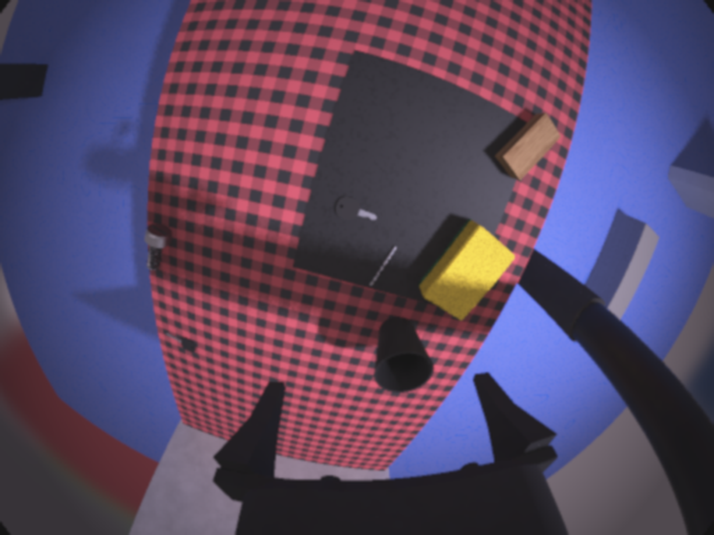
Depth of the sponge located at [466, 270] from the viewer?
around 284 millimetres

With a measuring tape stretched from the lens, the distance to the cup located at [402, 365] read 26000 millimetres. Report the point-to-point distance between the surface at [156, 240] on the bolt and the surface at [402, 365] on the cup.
around 345 millimetres

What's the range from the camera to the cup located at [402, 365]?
That 26000 millimetres doesn't fit this picture. I'd estimate 329 millimetres.

